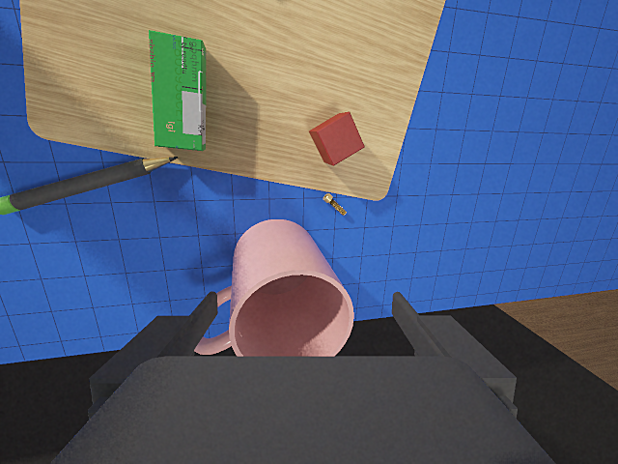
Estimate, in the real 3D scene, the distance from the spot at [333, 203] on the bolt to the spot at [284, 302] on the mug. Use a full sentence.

The Euclidean distance from the spot at [333, 203] on the bolt to the spot at [284, 302] on the mug measures 9.8 cm.

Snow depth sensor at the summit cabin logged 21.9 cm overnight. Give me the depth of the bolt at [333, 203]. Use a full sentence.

The distance between the lens and the bolt at [333, 203] is 24.8 cm.

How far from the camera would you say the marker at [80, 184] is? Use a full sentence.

Measured from the camera, the marker at [80, 184] is 19.6 cm away.

